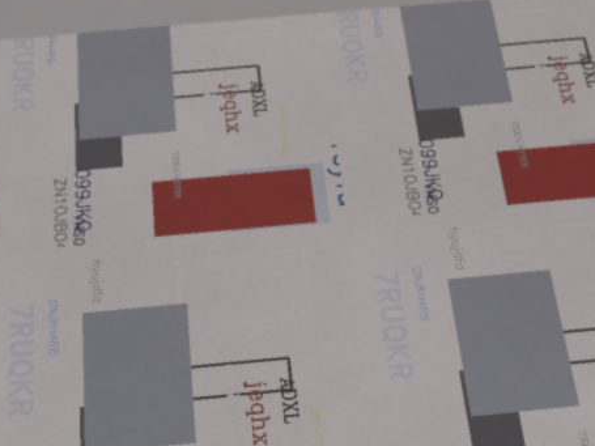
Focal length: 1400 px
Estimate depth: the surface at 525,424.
I'd estimate 20.6 cm.
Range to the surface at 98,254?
22.3 cm.
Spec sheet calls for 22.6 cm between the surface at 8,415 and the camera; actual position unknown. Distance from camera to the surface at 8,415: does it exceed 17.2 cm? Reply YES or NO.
YES
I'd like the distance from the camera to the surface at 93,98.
About 24 cm from the camera.
